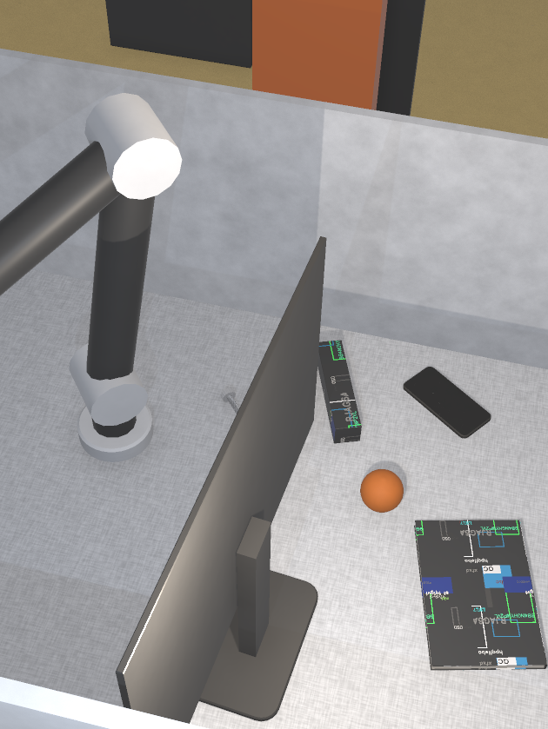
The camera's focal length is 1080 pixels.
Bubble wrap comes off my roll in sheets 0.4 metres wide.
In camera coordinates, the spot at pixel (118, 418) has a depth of 1.6 metres.
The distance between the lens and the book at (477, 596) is 1.6 metres.
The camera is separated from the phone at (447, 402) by 1.8 metres.
